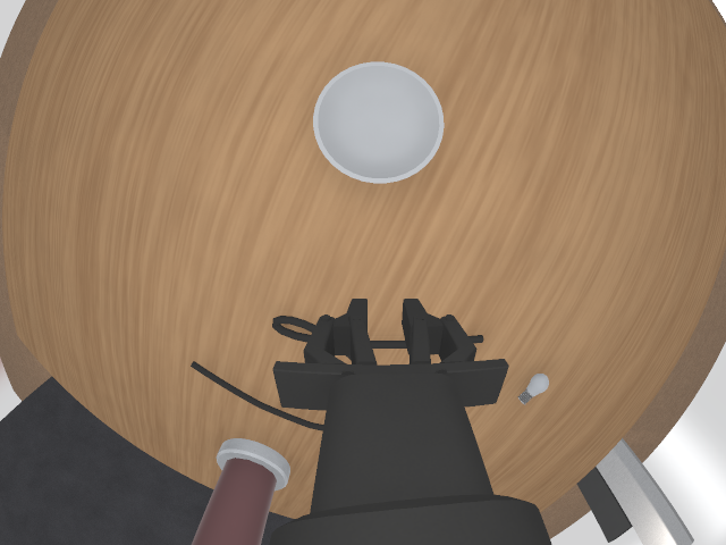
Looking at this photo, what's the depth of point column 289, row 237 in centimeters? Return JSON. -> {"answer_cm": 19.5}
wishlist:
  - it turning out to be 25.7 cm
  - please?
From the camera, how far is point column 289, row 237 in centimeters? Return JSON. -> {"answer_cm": 19.5}
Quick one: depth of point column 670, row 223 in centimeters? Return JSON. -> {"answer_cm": 18}
